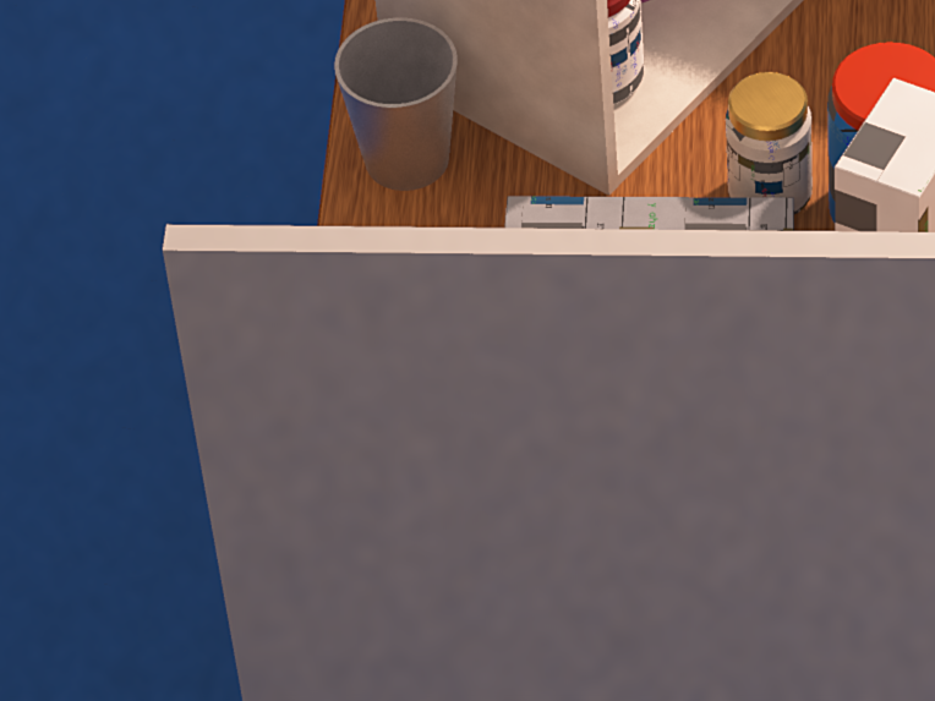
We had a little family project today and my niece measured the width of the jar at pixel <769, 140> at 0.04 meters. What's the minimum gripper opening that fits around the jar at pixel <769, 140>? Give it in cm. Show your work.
Physical size ≈ 4.0 cm (given)
No estimate is needed, so the answer is 4.0 cm.
